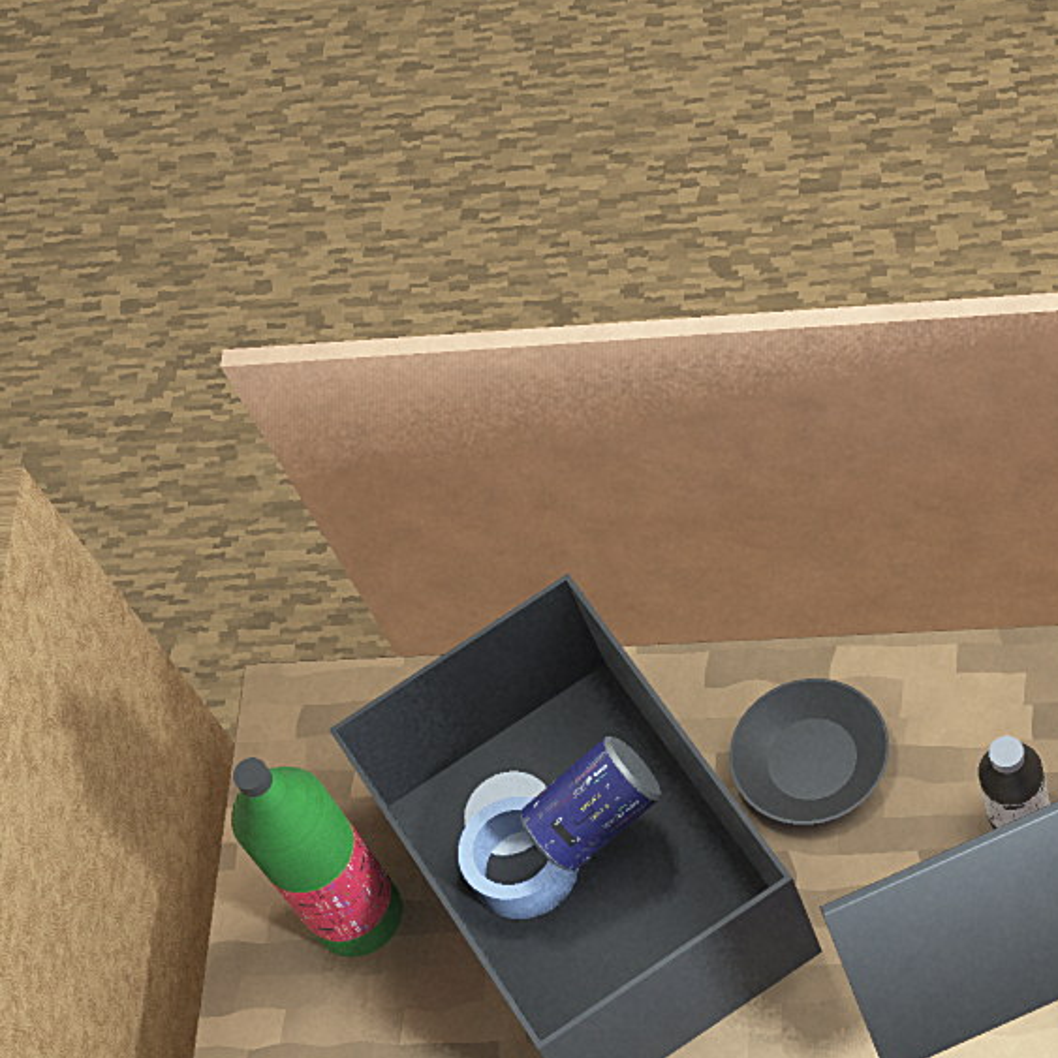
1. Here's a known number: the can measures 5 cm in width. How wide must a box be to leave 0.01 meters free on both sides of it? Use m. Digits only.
0.07
